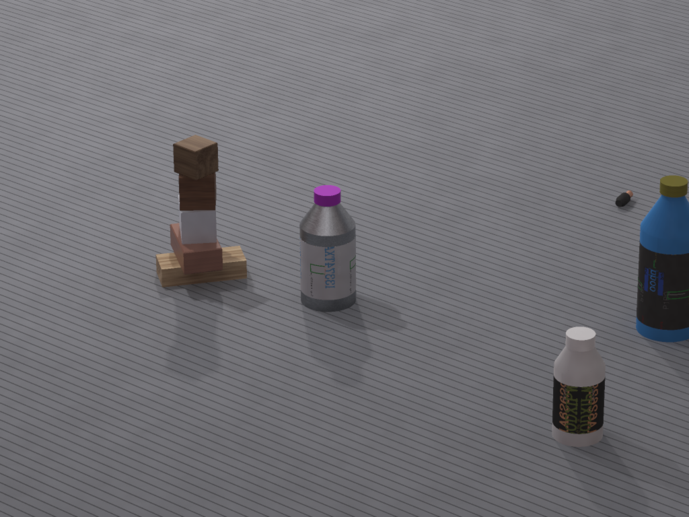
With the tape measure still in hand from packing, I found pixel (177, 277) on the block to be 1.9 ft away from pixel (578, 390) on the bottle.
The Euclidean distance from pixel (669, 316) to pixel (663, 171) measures 1.5 ft.
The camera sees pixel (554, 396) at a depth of 9.1 ft.
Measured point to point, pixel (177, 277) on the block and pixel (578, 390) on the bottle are 1.9 ft apart.
